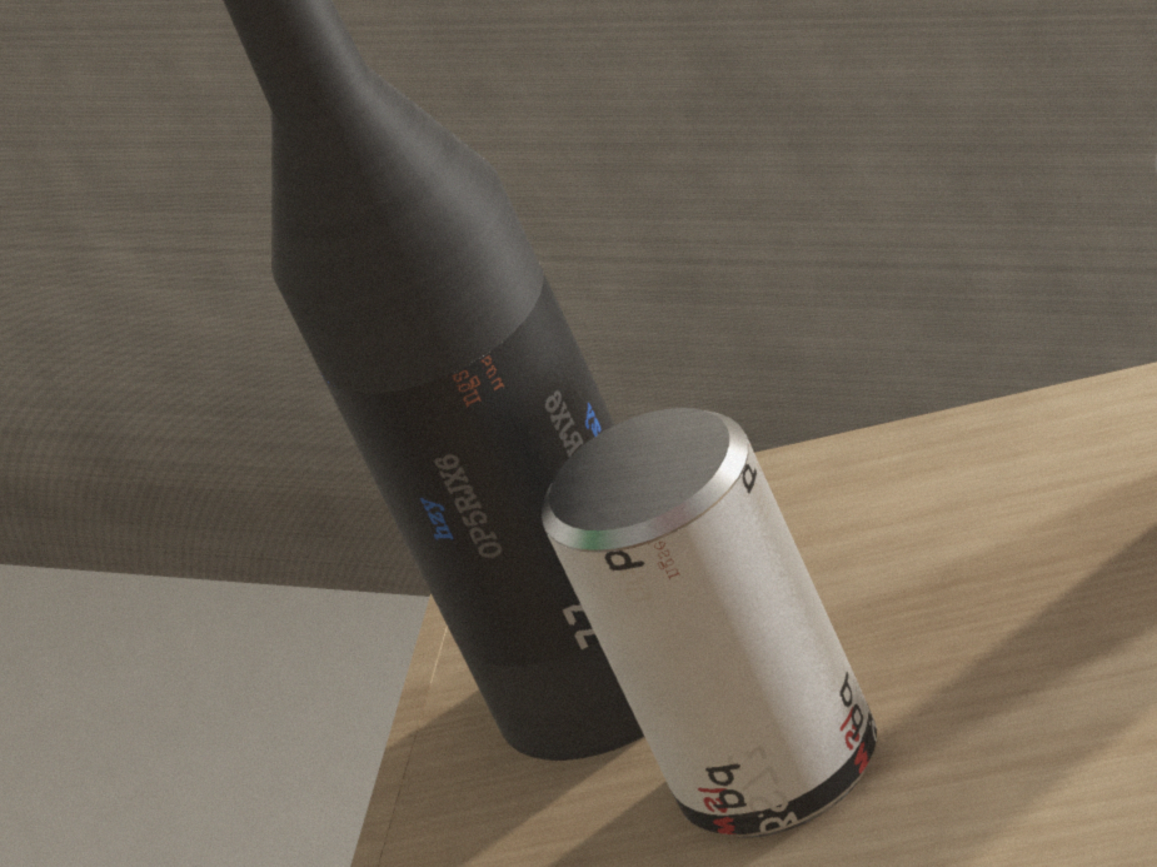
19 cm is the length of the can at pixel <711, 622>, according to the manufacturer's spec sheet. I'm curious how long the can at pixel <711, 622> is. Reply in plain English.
The true length of the can at pixel <711, 622>, not its pixel size, is 19 cm.
